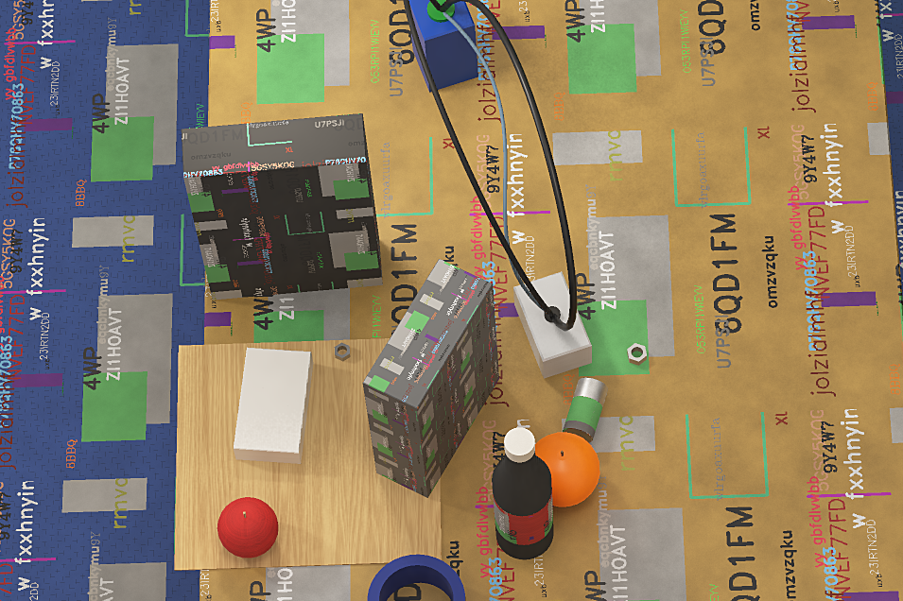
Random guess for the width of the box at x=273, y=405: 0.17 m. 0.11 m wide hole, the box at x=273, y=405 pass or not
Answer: yes
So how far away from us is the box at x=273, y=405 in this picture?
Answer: Looks like 3.55 m.
